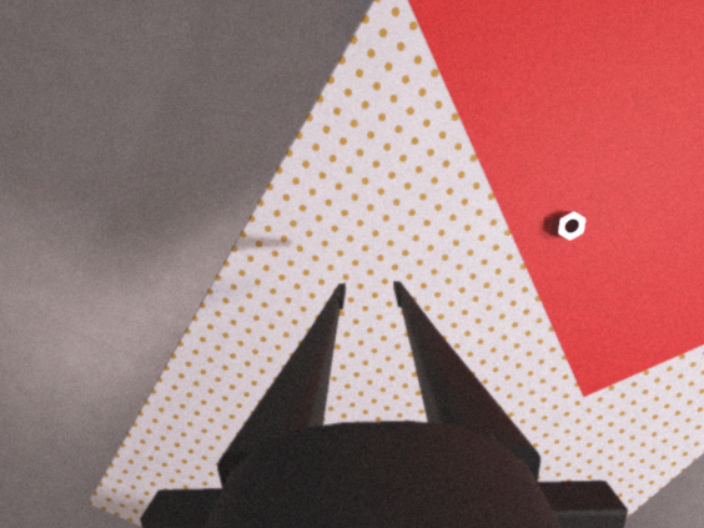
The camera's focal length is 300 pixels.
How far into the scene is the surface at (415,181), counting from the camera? Around 0.236 m.
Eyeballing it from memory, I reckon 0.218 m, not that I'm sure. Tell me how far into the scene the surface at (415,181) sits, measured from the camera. Approximately 0.236 m.
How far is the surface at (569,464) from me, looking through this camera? I'd say 0.313 m.
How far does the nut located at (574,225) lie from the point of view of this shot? 0.238 m or so.
